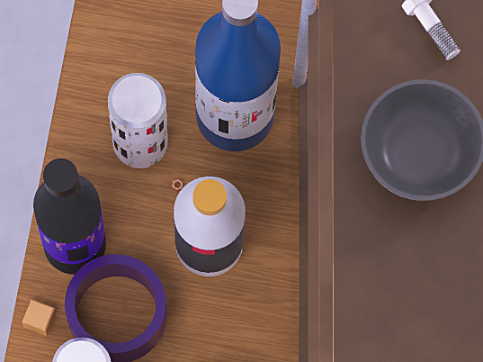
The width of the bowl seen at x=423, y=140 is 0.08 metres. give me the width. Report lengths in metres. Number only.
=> 0.08
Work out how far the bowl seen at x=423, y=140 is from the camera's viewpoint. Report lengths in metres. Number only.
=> 1.56
